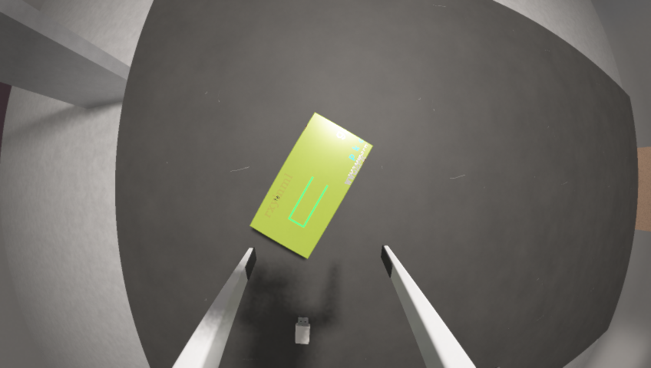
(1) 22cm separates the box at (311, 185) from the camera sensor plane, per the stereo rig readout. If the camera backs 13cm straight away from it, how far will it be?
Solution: Going by the figure you gave, it's 35cm.
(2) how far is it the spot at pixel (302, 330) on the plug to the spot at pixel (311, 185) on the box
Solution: I get 16.7cm.
